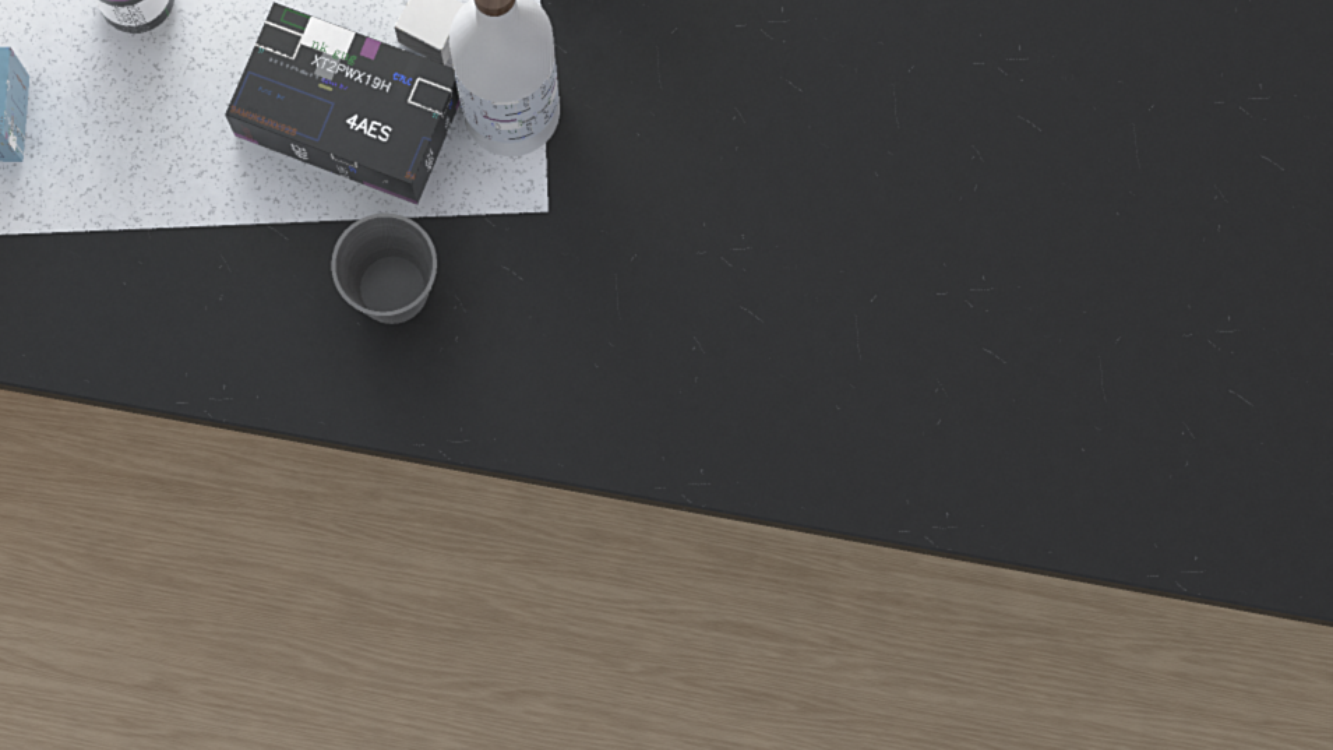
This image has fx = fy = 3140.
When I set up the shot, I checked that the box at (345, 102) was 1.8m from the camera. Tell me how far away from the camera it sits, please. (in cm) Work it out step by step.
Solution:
Depth ≈ 180.0 cm, as given
Answer: 180.0 cm
